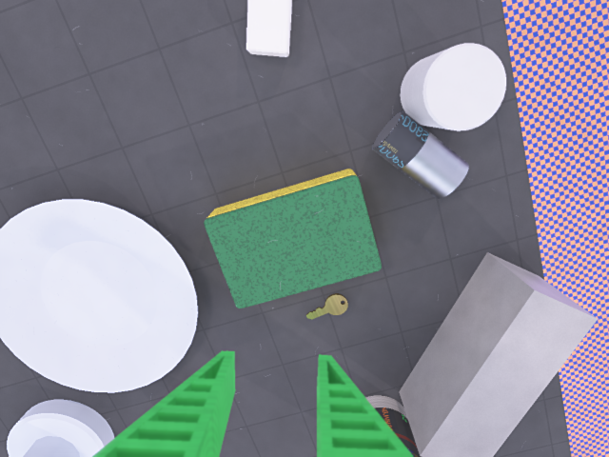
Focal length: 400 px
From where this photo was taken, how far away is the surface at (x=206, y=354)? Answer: 35.2 cm
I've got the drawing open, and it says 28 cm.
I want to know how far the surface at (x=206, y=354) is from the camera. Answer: 28 cm
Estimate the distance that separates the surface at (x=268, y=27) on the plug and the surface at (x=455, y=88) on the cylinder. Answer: 9.8 cm
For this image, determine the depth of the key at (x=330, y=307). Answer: 26.6 cm
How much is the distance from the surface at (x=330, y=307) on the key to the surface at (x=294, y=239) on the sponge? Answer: 6.5 cm
